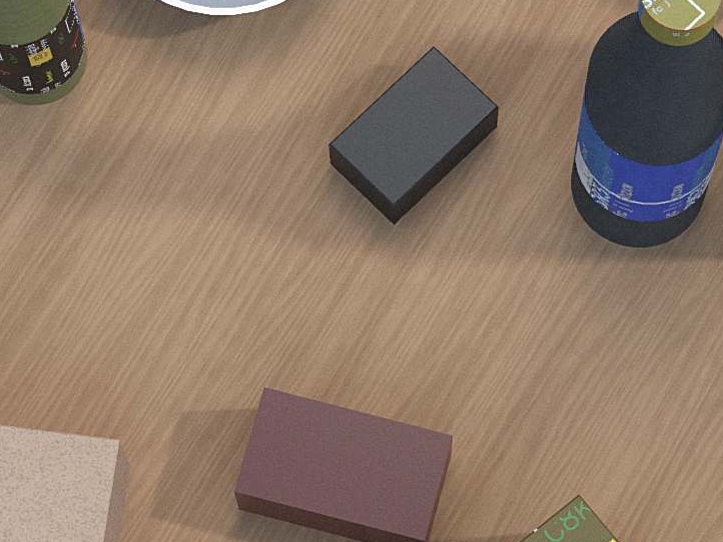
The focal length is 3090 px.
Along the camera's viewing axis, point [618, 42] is 1.21 metres out.
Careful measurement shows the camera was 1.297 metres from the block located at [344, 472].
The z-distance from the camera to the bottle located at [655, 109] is 1.209 metres.
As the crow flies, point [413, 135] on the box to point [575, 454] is 0.156 metres.
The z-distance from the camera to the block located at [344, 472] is 1.297 metres.
